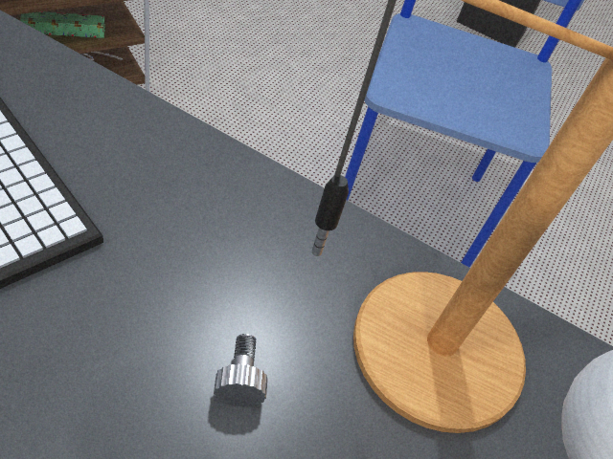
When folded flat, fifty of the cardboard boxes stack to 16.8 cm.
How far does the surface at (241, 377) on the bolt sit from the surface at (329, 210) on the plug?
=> roughly 16.8 cm
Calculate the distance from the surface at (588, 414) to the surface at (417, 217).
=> roughly 167.6 cm
